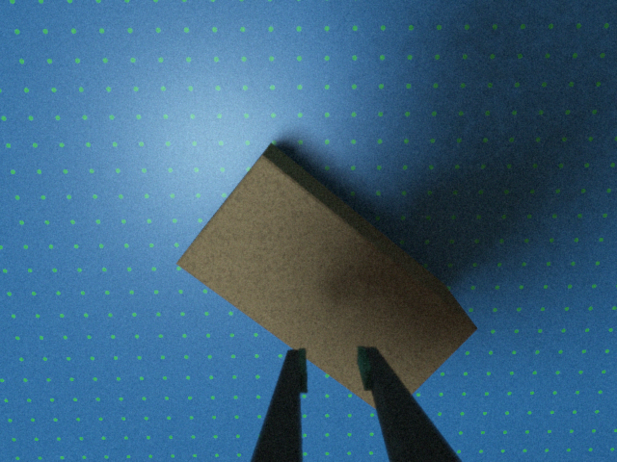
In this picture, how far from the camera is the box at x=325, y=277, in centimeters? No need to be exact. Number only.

18

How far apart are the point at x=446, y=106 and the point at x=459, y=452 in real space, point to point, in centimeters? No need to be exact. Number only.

17

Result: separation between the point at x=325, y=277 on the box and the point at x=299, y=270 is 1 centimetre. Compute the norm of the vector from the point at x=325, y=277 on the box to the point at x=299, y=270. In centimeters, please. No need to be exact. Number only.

1

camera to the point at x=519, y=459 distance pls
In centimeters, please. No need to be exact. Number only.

26

